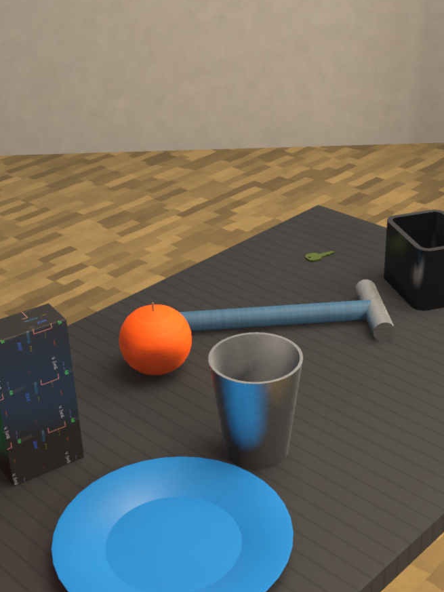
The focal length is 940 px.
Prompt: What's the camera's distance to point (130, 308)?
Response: roughly 1223 mm

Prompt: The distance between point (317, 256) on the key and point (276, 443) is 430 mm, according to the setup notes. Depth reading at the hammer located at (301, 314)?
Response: roughly 1072 mm

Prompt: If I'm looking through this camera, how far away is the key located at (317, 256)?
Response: roughly 1231 mm

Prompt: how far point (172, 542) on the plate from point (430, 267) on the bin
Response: roughly 474 mm

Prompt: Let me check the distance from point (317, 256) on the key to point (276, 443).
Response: 430 mm

